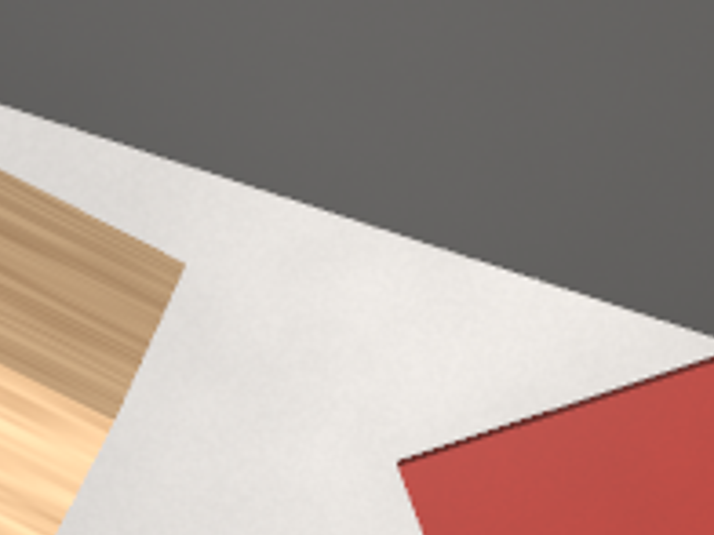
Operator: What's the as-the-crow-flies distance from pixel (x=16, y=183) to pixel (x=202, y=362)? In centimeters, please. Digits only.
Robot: 2.9
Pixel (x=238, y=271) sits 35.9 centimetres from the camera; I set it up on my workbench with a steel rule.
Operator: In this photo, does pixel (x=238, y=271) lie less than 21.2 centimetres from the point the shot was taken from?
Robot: No
